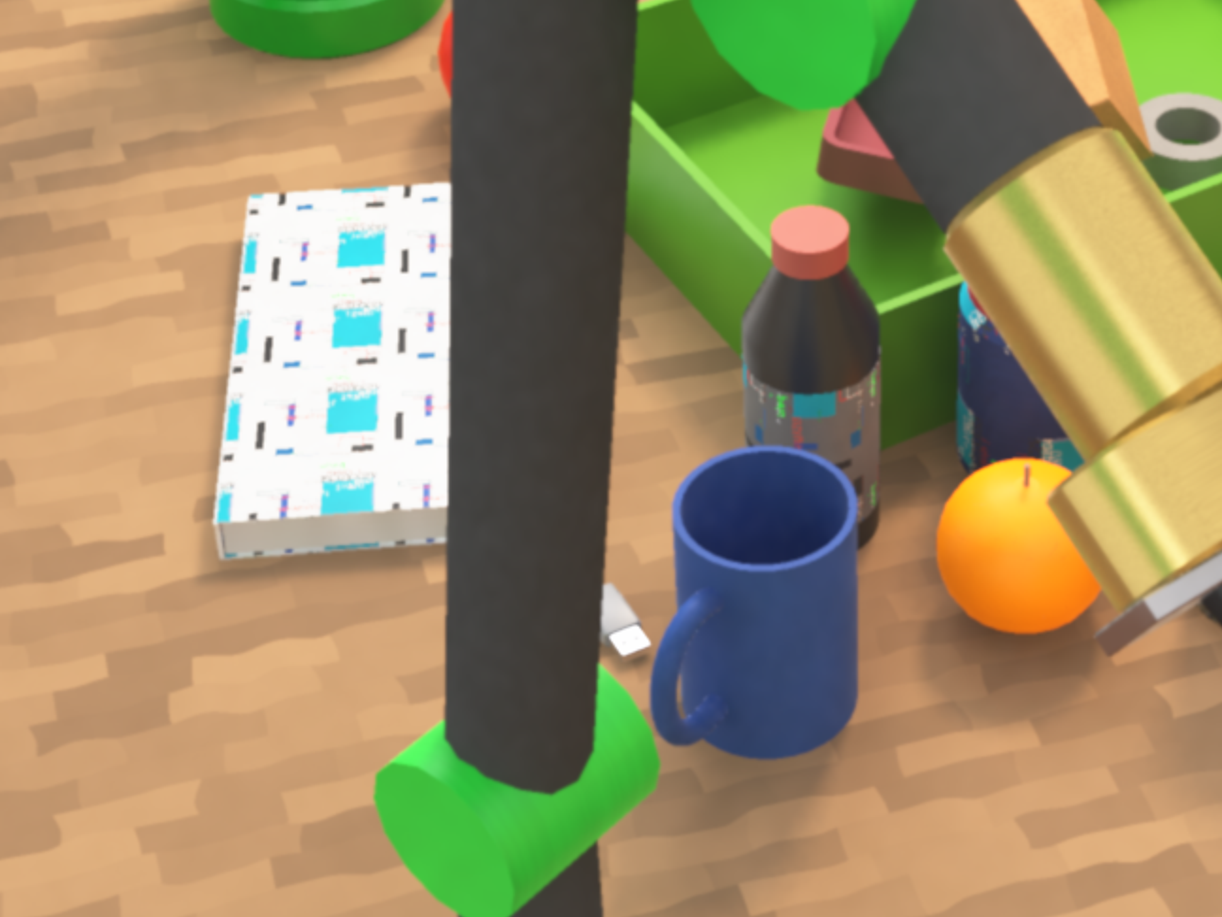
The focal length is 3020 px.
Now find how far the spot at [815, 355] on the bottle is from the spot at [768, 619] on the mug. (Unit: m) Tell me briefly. My estimate is 0.115 m.
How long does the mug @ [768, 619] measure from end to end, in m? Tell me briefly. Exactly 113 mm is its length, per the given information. 0.113 m end to end.
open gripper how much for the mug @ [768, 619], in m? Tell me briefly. 0.065 m
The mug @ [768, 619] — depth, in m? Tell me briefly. It's 1.065 m away.
